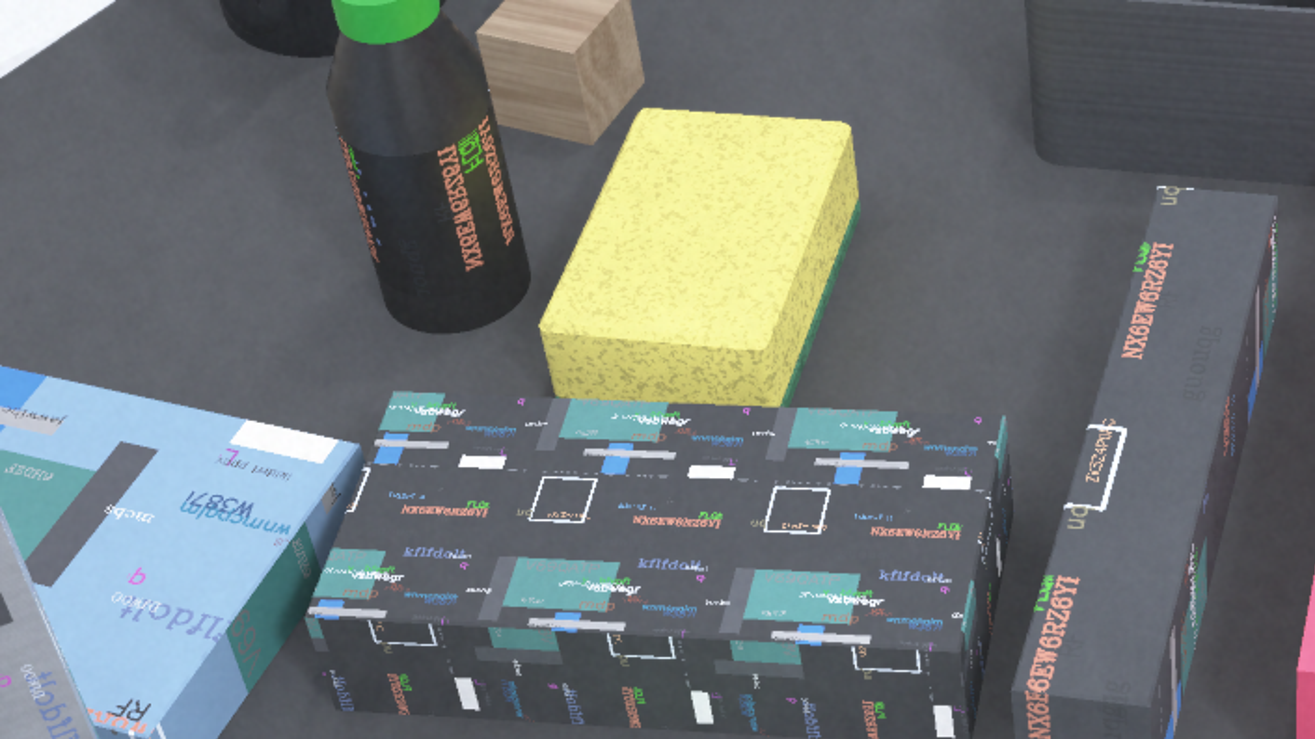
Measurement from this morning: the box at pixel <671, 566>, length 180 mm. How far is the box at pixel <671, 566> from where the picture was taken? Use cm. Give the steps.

Actual size = 18.0 cm (given)
Edge pixels: (334, 543), (998, 582)
Apparent size = √((998 − 334)² + (582 − 543)²) = 665 px
Focal length ≈ 3010 px
Depth = focal length × actual size / apparent size = 3010 × 18.0 / 665 = 81.5 cm
